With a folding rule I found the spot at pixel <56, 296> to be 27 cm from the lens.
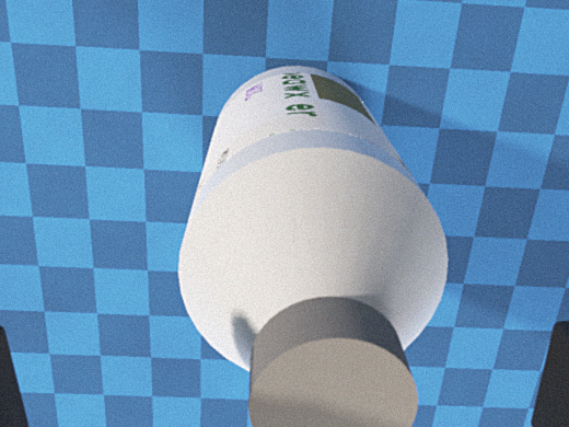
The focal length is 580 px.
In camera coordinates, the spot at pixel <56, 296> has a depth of 27 cm.
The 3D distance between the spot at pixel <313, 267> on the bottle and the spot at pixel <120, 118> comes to 15 cm.
